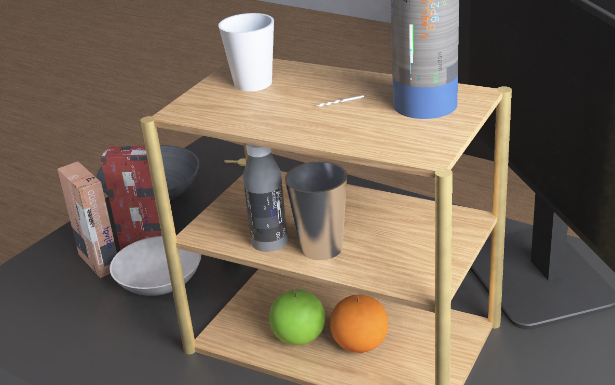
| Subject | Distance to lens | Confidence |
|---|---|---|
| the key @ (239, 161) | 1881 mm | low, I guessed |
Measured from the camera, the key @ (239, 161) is 1732 mm away.
